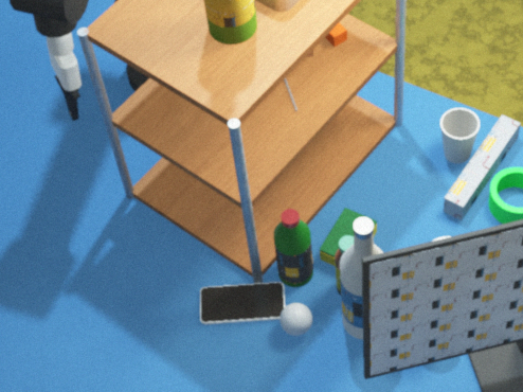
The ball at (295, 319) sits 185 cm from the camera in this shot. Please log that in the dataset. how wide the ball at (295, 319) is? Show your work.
Distance ≈ 185.0 cm (as stated)
Endpoints: (280, 319), (311, 319)
Apparent span = 311 - 280 = 31 px
Focal length ≈ 1210 px
Real span = distance * apparent span / focal length = 185.0 * 31 / 1210 = 4.7 cm
